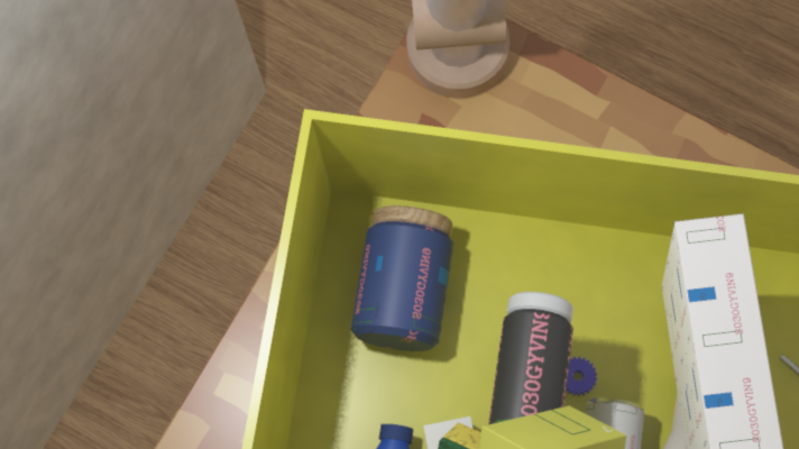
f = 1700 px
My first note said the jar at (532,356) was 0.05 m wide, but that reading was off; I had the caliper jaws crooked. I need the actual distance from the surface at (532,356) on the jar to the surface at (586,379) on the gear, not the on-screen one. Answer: Close to 0.16 m.
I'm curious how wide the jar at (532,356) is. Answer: Maybe 0.06 m.
